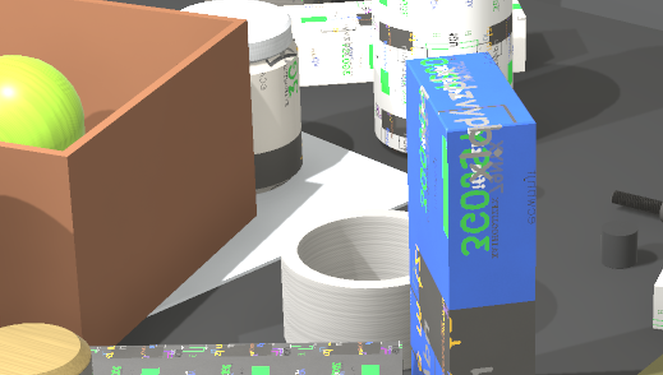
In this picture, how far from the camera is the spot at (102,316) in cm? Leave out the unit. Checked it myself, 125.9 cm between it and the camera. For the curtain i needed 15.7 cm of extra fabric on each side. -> 125.9
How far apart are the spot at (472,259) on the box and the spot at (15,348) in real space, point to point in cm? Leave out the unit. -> 22.3
